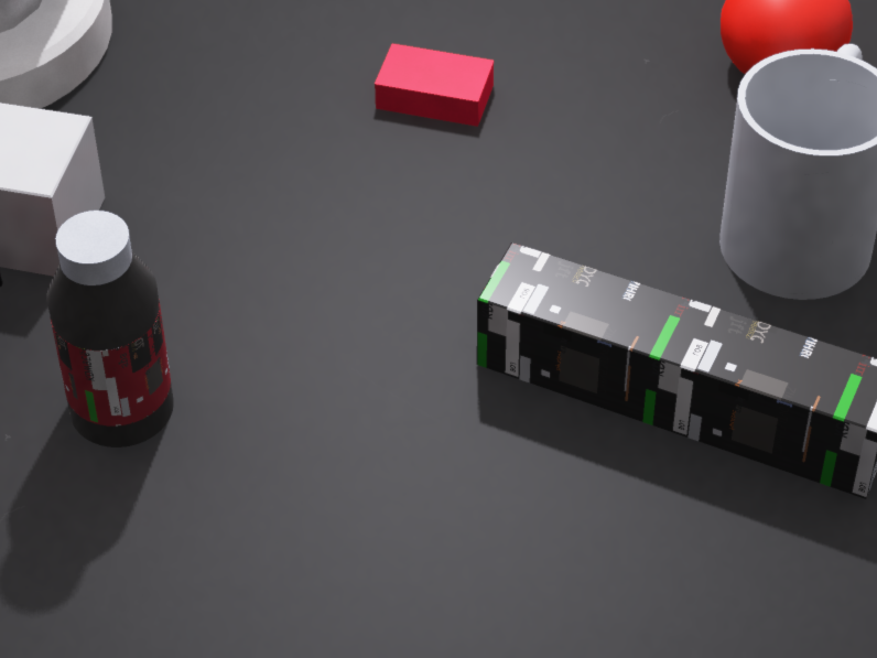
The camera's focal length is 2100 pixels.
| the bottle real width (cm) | 4.5 |
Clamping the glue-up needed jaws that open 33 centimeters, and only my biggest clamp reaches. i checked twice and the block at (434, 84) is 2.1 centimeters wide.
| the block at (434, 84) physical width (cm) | 2.1 |
